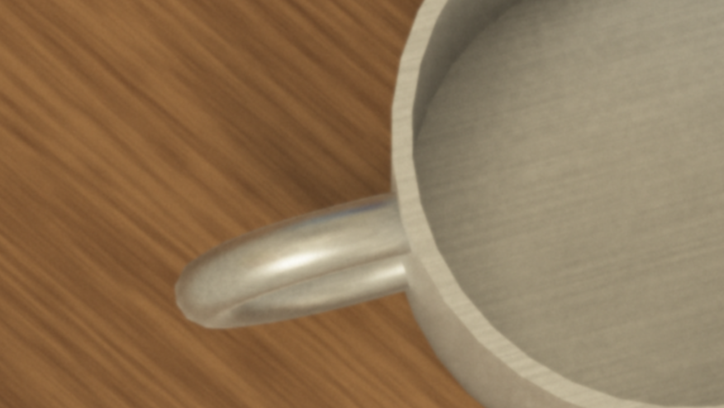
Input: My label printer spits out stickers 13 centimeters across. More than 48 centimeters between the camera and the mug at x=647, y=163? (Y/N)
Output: Y.
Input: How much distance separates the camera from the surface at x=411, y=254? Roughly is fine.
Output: Roughly 64 centimeters.
